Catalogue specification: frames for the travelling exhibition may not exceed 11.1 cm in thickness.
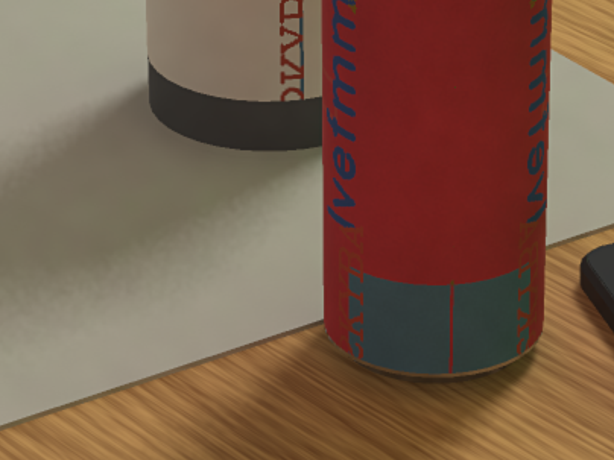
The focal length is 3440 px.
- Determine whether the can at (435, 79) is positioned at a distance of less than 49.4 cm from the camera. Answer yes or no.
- no
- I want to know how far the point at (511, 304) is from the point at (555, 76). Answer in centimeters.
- About 17.1 cm.
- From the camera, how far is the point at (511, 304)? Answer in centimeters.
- Around 81.2 cm.
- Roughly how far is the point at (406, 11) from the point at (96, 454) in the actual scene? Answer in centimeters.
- Approximately 12.5 cm.
